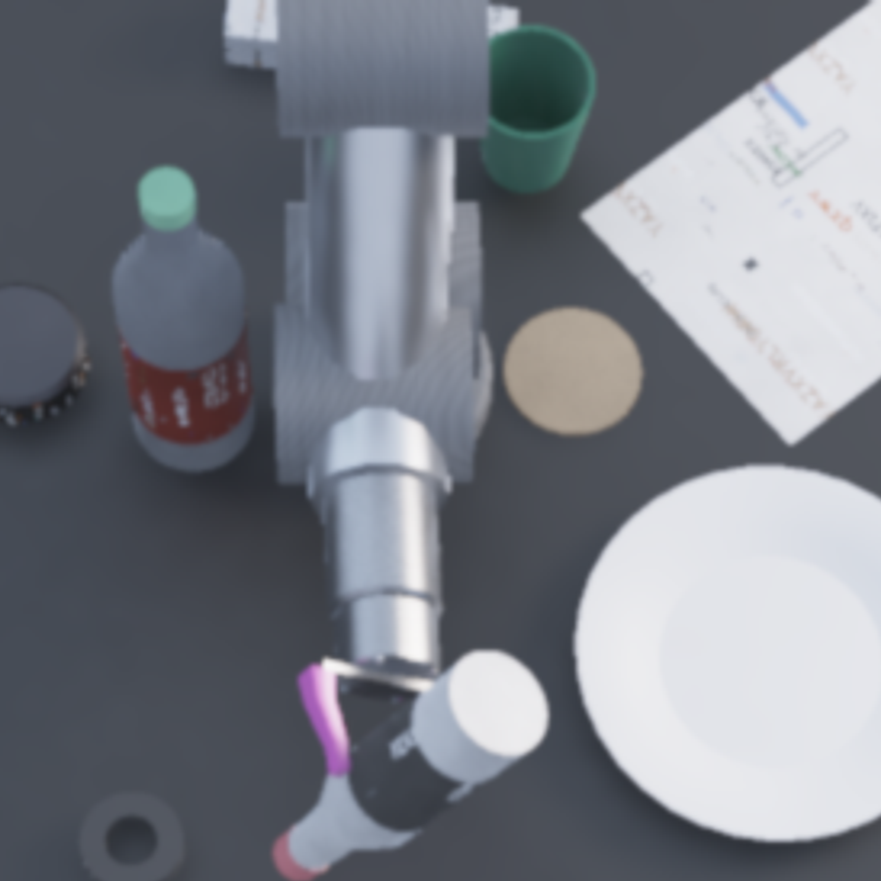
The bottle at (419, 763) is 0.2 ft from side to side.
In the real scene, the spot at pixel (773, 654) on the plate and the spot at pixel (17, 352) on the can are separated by 1.8 ft, point to point.
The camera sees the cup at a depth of 8 ft.
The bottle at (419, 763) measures 0.2 ft across.
